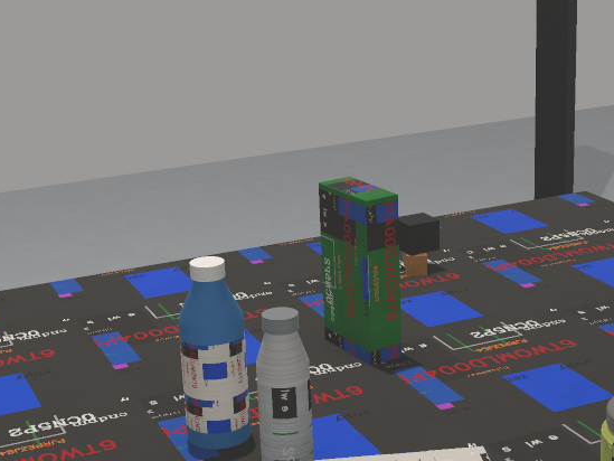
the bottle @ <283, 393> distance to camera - 106.6 cm
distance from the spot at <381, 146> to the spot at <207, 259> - 490.9 cm
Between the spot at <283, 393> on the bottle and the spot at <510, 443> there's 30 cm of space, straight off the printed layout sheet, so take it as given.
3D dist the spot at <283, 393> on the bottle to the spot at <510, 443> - 30 cm
